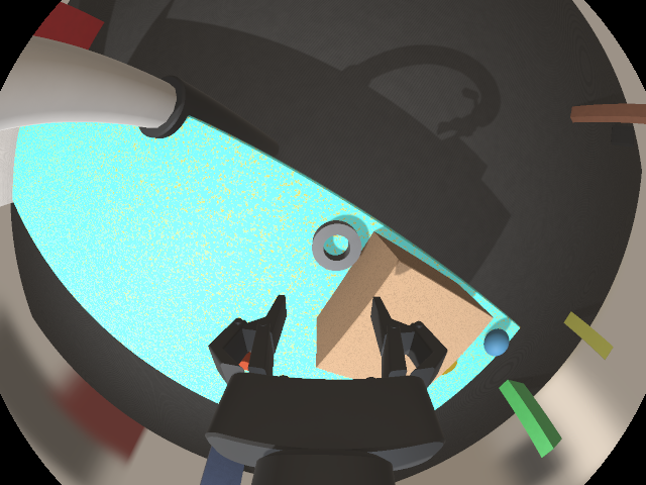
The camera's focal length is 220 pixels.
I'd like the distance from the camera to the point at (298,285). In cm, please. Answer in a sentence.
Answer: Along the camera's viewing axis, the point at (298,285) is 29.5cm out.
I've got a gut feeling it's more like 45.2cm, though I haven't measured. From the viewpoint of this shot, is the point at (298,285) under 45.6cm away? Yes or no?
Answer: yes
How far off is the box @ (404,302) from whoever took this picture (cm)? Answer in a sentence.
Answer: The camera sees the box @ (404,302) at a depth of 19.4cm.
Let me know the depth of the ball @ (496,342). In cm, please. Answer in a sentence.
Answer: The z-distance from the camera to the ball @ (496,342) is 30cm.
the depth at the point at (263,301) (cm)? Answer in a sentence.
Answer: In camera coordinates, the point at (263,301) has a depth of 30.3cm.
